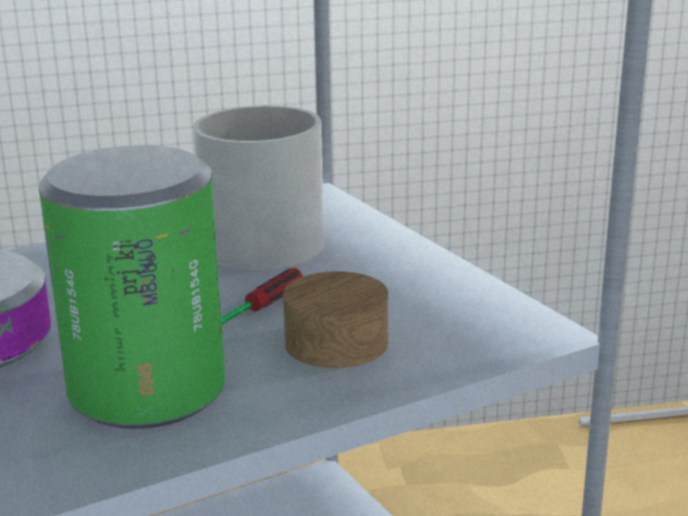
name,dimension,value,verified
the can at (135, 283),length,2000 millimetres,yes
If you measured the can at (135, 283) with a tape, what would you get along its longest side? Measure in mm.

Roughly 125 millimetres. The 2000 millimetres figure must have the wrong number or unit.

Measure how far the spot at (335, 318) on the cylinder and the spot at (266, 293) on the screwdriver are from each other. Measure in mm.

78 millimetres.

